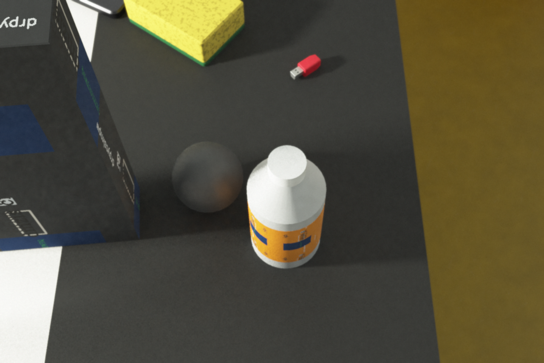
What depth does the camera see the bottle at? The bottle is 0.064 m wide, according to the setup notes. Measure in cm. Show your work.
Actual size ~ 6.4 cm (your figure)
Endpoints: (247, 202), (323, 211)
Size in pixels = sqrt((323 - 247)**2 + (211 - 202)**2) = 77 px
Focal length ~ 680 px
Distance = focal length * actual size / size in pixels = 680 * 6.4 / 77 = 56.5 cm
